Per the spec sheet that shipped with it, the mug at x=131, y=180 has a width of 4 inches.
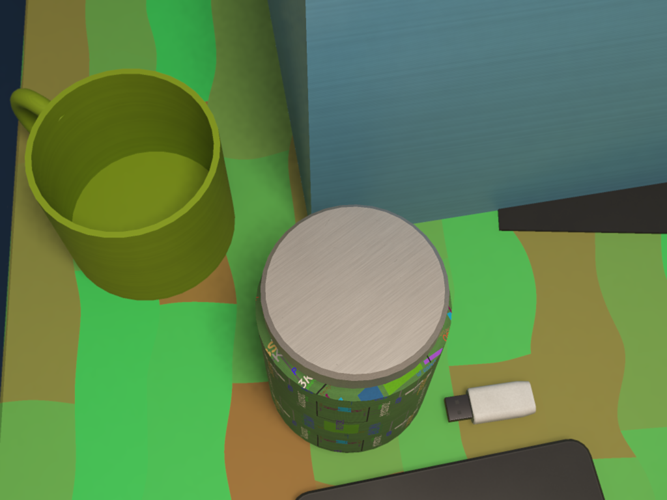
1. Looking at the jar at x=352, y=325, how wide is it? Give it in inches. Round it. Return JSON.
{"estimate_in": 4}
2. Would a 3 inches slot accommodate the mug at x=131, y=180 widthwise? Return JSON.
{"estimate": false}
